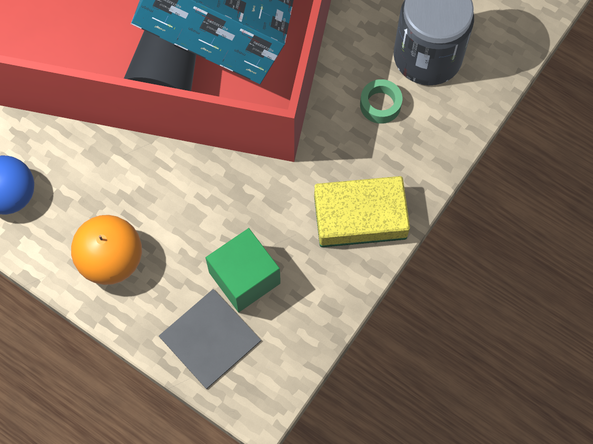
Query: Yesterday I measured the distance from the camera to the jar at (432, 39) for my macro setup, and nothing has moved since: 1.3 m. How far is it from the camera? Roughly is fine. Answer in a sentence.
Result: Measured from the camera, the jar at (432, 39) is 1.3 m away.
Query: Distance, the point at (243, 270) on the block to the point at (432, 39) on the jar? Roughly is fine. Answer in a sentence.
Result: The distance from the point at (243, 270) on the block to the point at (432, 39) on the jar is 0.3 m.
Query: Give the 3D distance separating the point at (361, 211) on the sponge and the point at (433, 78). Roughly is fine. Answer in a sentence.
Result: Between the point at (361, 211) on the sponge and the point at (433, 78), the distance is 0.2 m.
